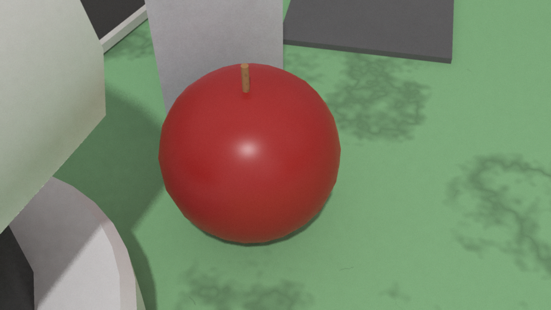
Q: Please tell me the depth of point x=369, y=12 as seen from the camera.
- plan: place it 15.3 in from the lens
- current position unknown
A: 13.1 in
